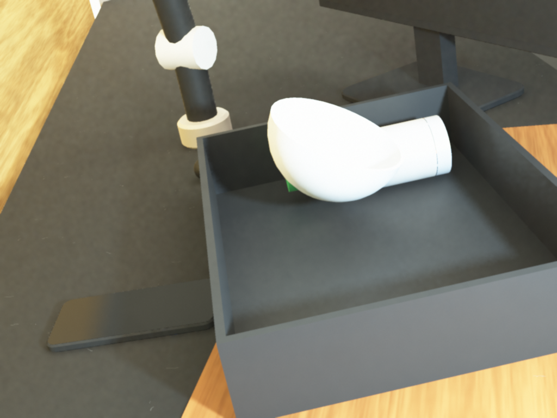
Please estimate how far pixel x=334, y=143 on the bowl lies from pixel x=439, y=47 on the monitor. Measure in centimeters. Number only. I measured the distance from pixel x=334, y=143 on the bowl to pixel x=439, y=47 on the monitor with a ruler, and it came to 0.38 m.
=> 38
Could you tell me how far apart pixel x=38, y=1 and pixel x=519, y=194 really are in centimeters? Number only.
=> 145.4
